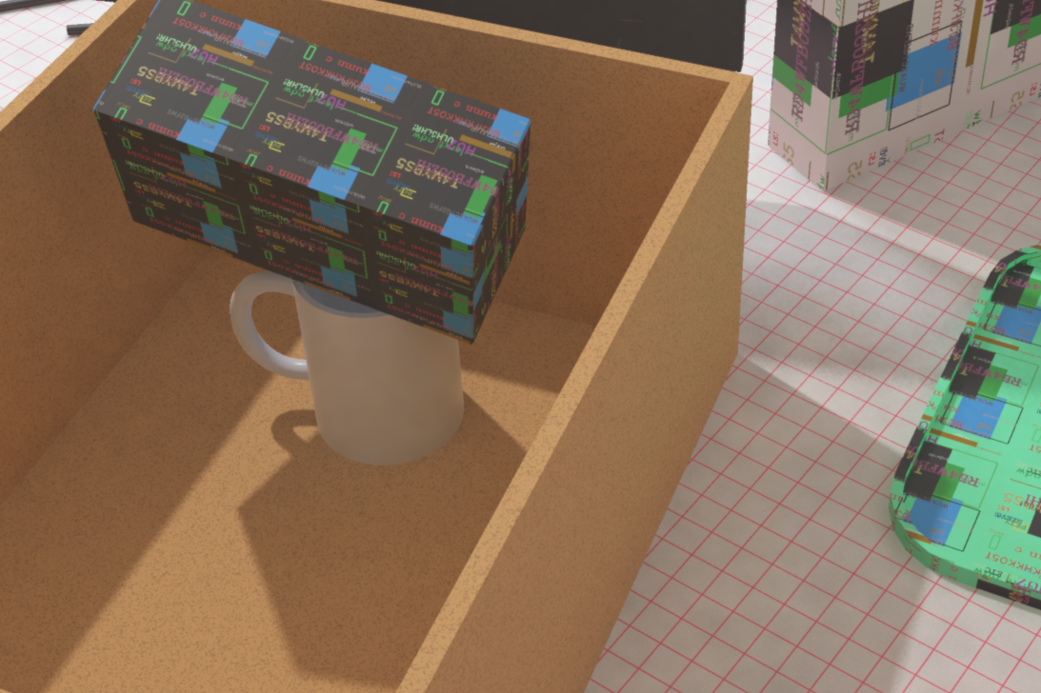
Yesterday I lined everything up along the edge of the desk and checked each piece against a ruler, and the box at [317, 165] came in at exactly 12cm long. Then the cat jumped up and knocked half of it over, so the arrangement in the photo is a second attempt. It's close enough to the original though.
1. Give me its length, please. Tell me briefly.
The answer is 12cm.
